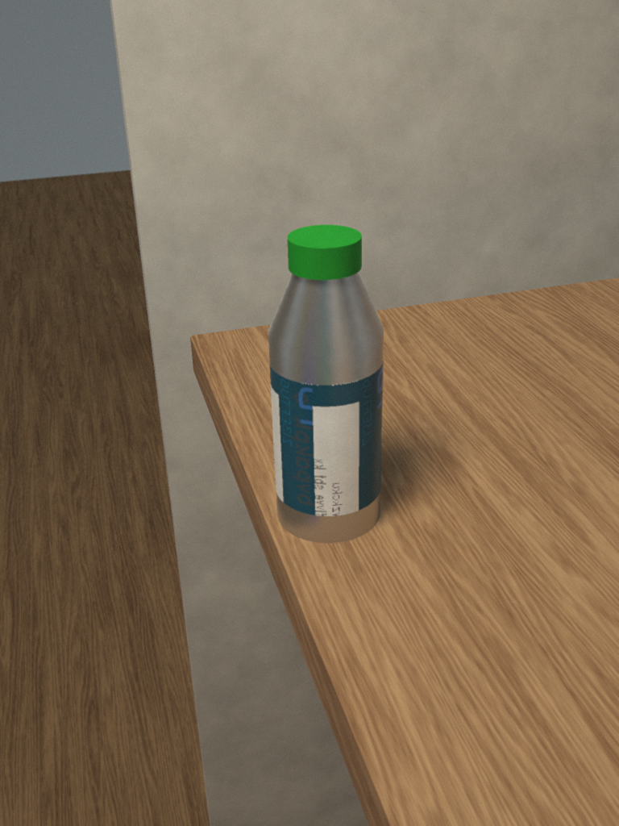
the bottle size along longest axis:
5.5 inches
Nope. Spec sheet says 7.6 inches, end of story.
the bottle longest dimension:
7.6 inches
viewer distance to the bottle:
19.6 inches
